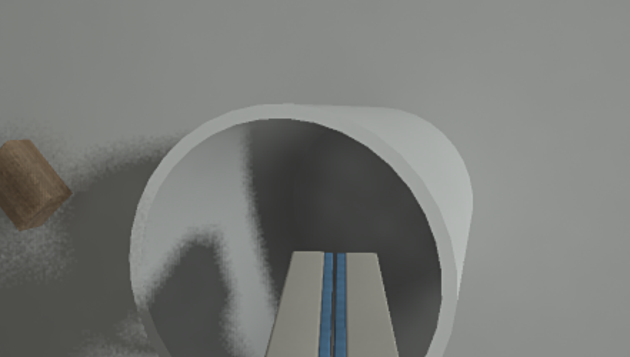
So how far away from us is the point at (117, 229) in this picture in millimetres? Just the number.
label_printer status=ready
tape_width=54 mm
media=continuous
264
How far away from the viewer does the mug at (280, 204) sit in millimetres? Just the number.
220
